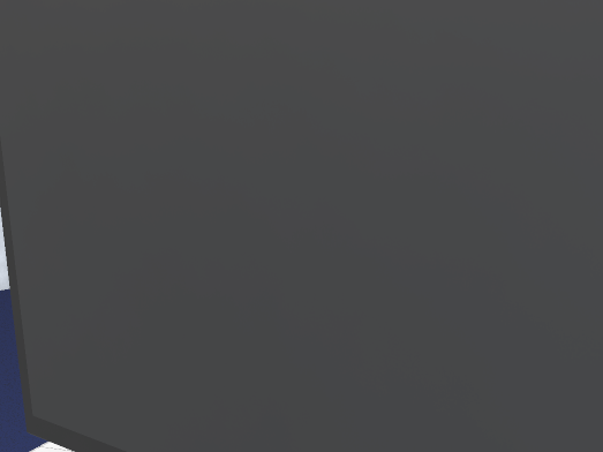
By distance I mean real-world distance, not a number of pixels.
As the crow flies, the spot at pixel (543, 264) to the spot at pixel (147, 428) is 255 mm.
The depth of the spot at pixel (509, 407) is 468 mm.
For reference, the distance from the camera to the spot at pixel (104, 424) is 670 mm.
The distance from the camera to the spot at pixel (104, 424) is 670 mm.
